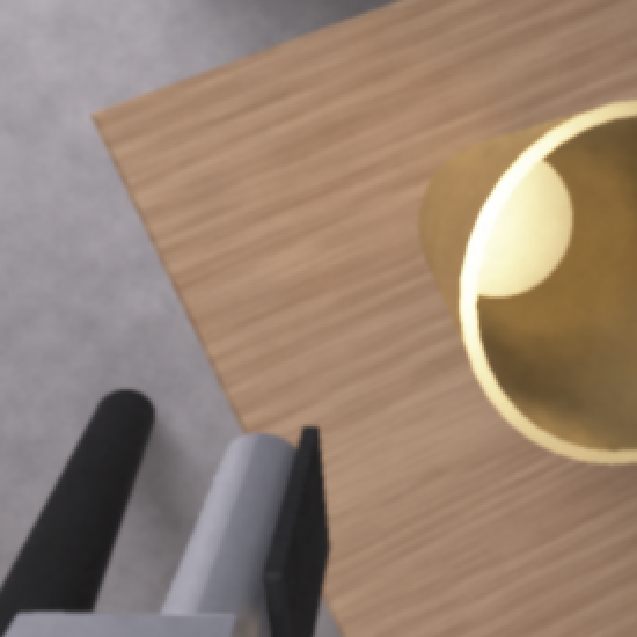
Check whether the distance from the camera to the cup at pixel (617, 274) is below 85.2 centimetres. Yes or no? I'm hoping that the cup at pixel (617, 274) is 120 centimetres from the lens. yes
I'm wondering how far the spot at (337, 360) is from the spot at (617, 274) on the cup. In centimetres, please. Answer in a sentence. Going straight from the spot at (617, 274) on the cup to the spot at (337, 360) covers 9.7 centimetres.
